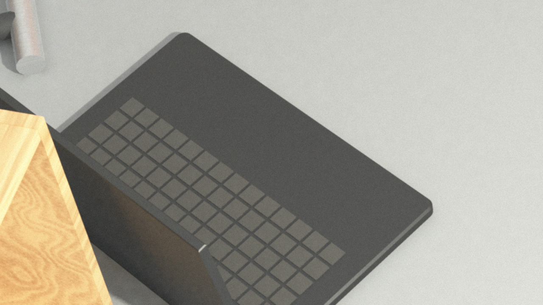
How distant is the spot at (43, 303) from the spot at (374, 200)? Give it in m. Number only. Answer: 0.3
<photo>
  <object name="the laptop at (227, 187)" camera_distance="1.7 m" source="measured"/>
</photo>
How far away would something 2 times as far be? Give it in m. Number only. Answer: 3.4
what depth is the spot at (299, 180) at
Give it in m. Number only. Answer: 1.7
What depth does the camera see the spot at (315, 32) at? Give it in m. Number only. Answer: 1.8
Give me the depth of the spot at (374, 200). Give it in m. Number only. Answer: 1.7
